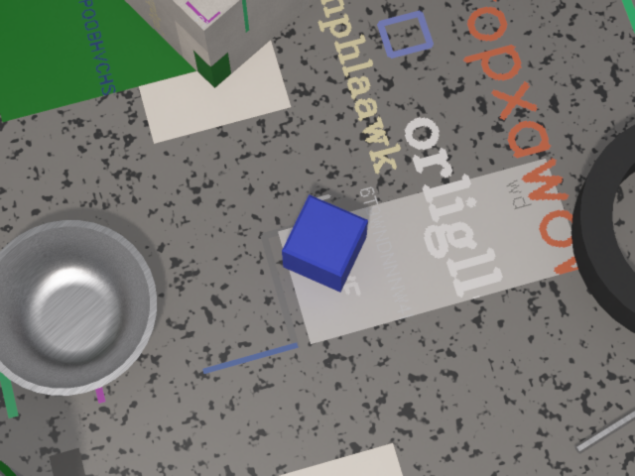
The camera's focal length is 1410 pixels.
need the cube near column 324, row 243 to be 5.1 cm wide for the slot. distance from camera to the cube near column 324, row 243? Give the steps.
True span ≈ 3.2 cm
Opposite edges: (293, 228), (356, 258)
Span in pixels = √((356 − 293)² + (258 − 228)²) = 70 px
Depth = focal length × true span / span in pixels = 1410 × 3.2 / 70 = 64.5 cm
